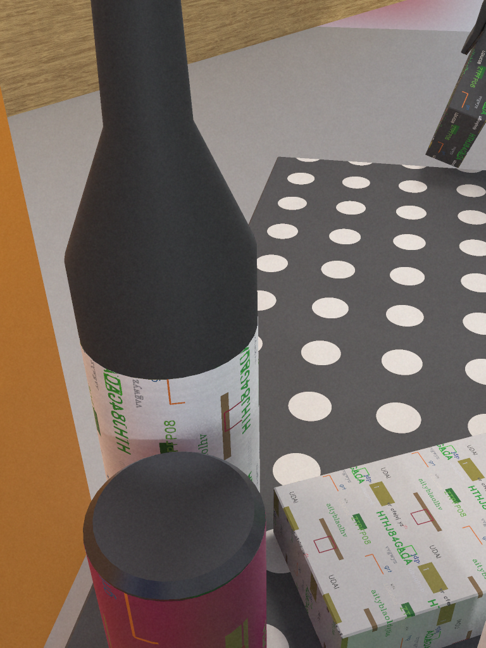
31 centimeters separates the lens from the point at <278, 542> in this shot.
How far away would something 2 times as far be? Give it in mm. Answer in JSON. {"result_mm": 620}
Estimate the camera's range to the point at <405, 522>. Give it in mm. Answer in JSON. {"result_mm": 282}
